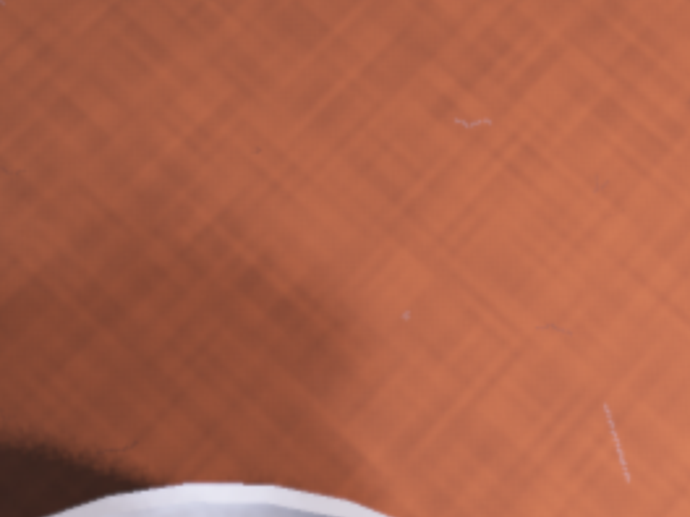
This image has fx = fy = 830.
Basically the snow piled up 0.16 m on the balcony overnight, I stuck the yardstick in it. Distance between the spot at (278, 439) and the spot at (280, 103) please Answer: Roughly 0.086 m.
